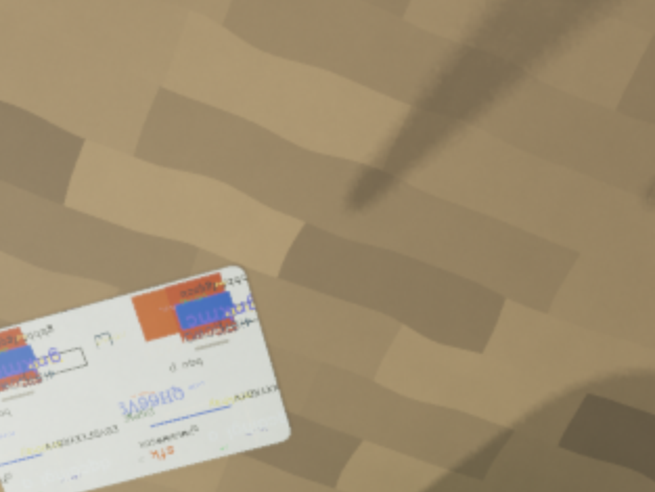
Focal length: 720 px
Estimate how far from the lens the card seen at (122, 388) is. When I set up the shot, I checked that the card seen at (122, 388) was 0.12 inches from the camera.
It looks closer to 7.6 inches, so I'd double-check that 0.12 inches.

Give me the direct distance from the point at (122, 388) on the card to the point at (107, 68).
My estimate is 3.4 inches.

